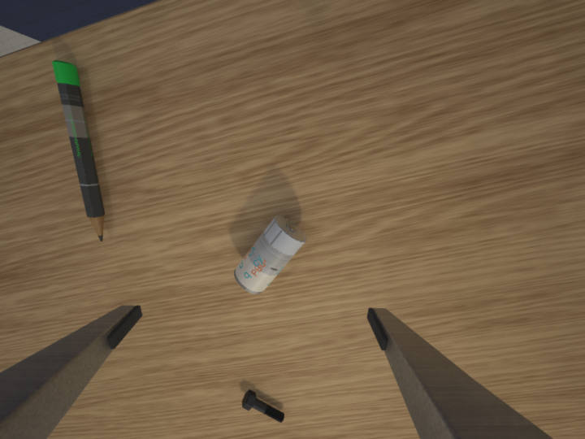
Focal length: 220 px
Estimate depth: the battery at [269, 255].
The battery at [269, 255] sits about 14 cm away.
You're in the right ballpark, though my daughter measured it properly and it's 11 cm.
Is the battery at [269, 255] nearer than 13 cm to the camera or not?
Yes.
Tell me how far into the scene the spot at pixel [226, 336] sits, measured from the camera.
That's 15 cm.
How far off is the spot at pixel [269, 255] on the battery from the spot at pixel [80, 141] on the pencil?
11 cm
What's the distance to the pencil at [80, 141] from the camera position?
That's 11 cm.
